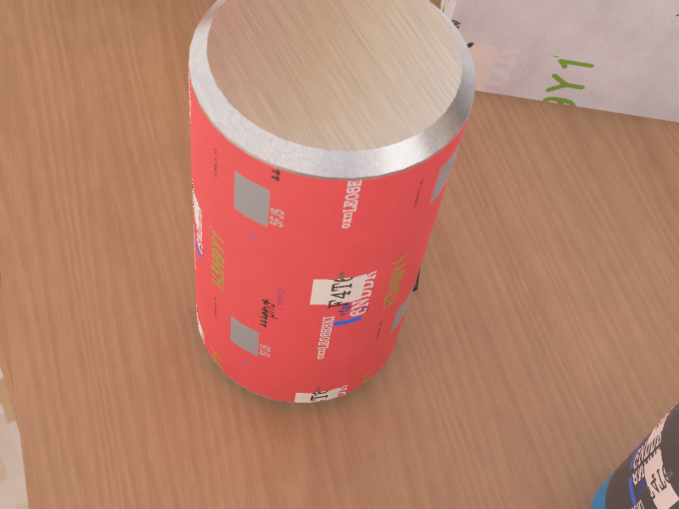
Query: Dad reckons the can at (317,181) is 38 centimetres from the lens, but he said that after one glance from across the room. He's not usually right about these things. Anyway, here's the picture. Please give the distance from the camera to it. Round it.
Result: Around 21 centimetres
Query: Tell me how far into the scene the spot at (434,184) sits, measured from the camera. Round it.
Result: Around 23 centimetres
